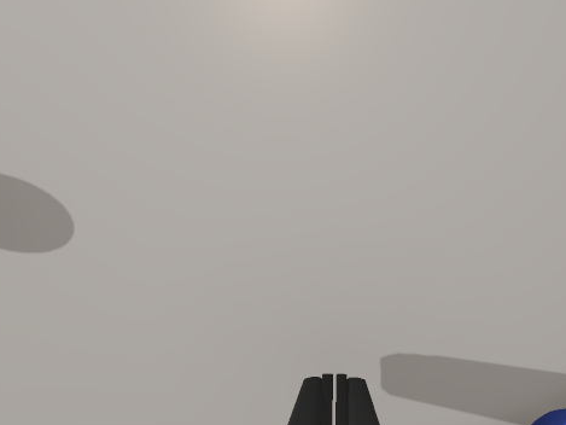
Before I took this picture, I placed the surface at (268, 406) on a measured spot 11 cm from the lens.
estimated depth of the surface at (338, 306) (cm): 9.4
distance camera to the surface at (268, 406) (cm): 11
